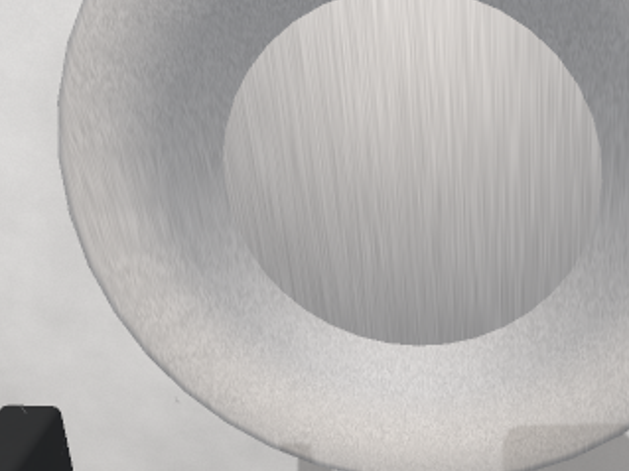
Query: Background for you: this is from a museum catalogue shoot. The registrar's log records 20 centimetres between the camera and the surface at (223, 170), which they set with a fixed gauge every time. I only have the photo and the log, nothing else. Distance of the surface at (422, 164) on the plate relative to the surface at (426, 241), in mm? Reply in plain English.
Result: Taking depth into account, the surface at (422, 164) on the plate and the surface at (426, 241) are 22 mm apart.
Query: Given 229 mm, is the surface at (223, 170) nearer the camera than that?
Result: Yes.
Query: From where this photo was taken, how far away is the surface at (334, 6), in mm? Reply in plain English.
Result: In camera coordinates, the surface at (334, 6) has a depth of 175 mm.
